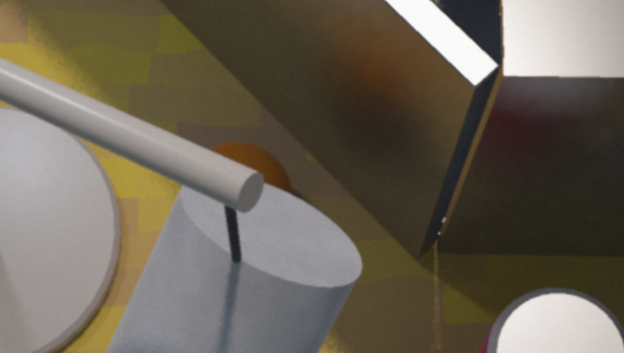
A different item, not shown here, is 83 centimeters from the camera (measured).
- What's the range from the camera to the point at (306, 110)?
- 72.2 centimeters
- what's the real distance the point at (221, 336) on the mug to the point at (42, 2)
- 39.9 centimeters
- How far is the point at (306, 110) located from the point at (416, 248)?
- 9.6 centimeters
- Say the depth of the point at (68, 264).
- 74.1 centimeters
